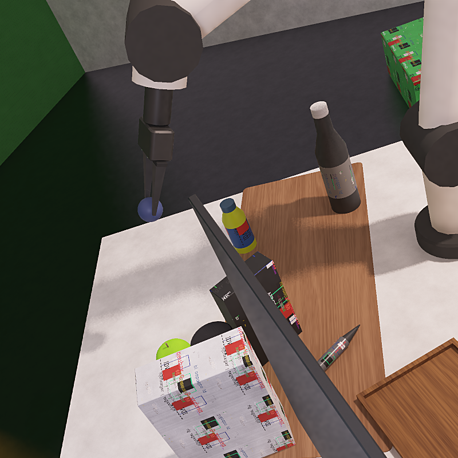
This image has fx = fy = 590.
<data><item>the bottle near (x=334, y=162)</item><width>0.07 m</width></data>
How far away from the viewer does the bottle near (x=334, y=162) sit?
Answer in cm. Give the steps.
Physical size = 7.0 cm, as given
Edge pixels: (317, 161), (348, 153)
Size in the image = sqrt((348 - 317)^2 + (161 - 153)^2) = 32 px
Distance = focal length * physical size / size in the image = 590 * 7.0 / 32 = 129.1 cm
